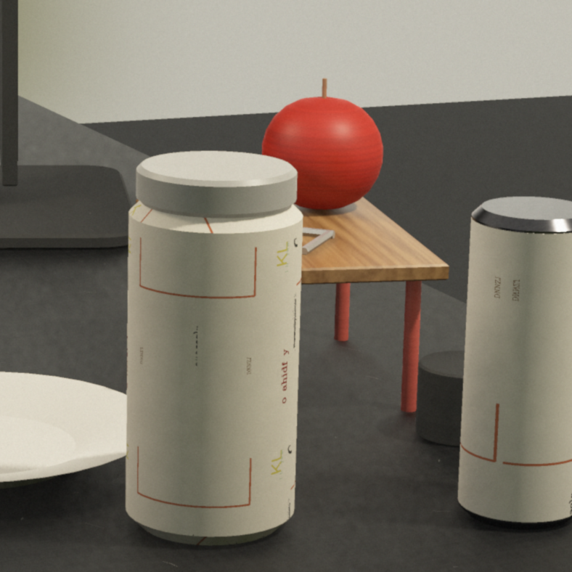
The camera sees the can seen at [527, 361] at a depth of 96 centimeters.
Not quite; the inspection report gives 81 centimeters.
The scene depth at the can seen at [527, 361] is 81 centimeters.
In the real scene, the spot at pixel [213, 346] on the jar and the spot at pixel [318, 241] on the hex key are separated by 18 centimeters, point to point.
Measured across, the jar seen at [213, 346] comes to 6 centimeters.
